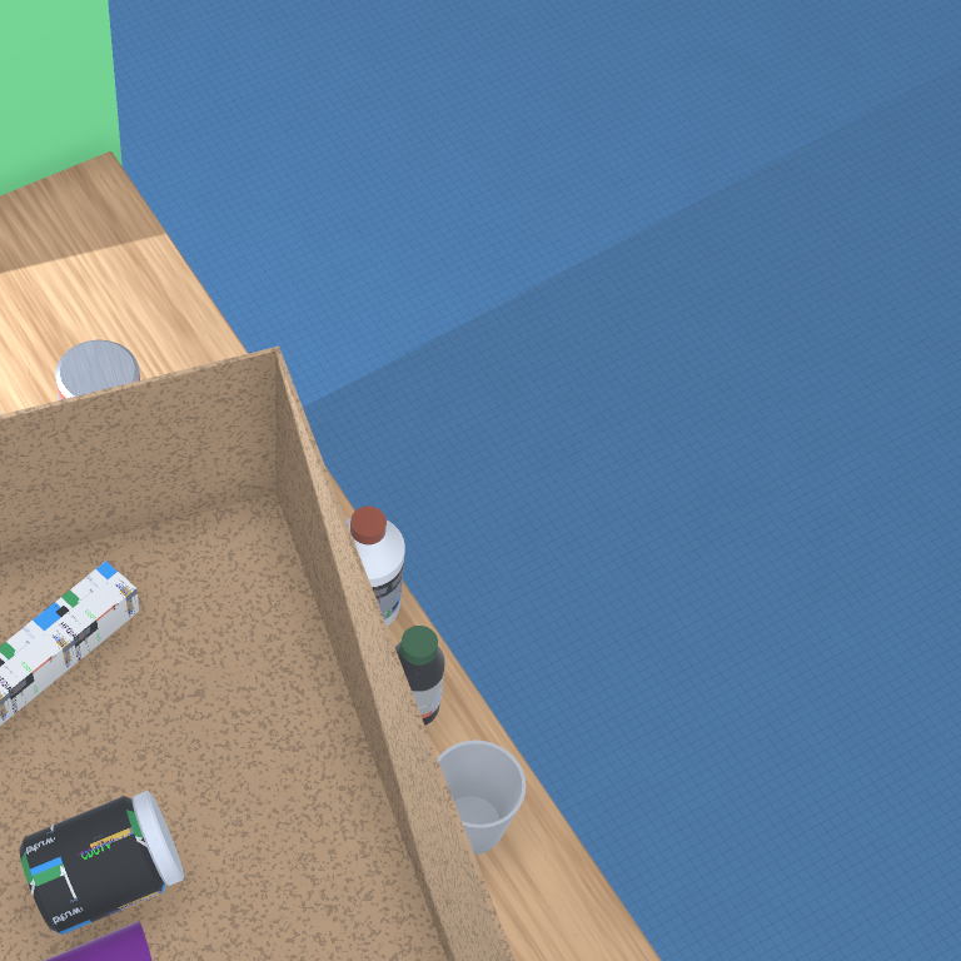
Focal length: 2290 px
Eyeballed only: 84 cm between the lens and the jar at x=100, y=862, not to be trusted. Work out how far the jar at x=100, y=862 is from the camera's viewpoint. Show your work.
Physical span ~ 8.2 cm
Edge pixels: (80, 813), (120, 910)
Span in pixels = sqrt((120 - 80)**2 + (910 - 813)**2) = 105 px
Distance = focal length * physical span / span in pixels = 2290 * 8.2 / 105 = 178.8 cm
